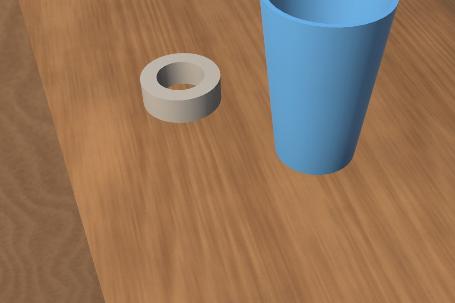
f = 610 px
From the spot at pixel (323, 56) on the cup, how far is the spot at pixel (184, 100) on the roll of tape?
12.3 centimetres

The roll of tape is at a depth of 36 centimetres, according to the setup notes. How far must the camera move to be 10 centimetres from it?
26 centimetres

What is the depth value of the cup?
27.8 centimetres

